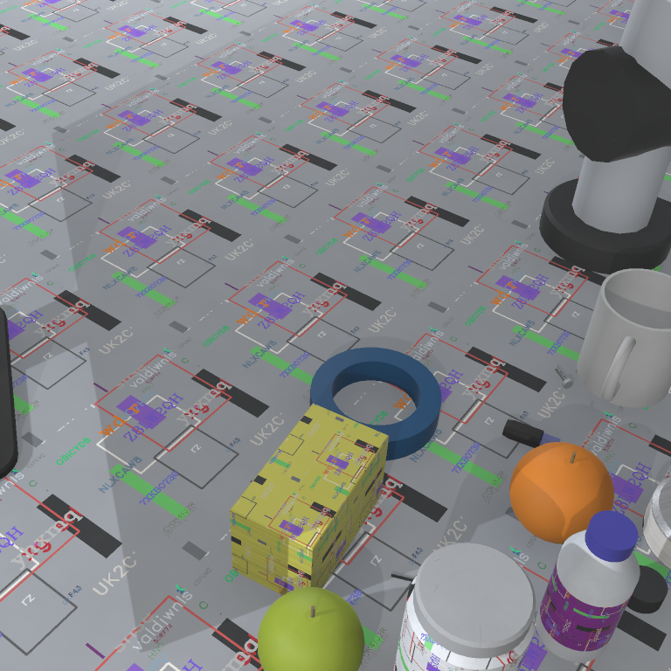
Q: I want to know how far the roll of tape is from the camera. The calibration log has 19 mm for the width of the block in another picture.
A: 825 mm
